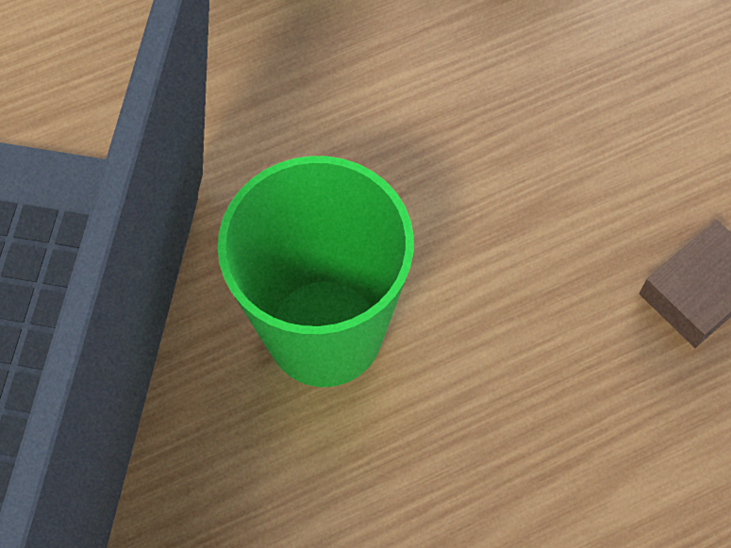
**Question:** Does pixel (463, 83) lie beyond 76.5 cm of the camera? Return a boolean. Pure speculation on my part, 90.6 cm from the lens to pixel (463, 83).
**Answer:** false

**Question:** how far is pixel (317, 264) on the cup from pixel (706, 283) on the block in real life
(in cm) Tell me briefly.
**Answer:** Just about 16.5 cm.

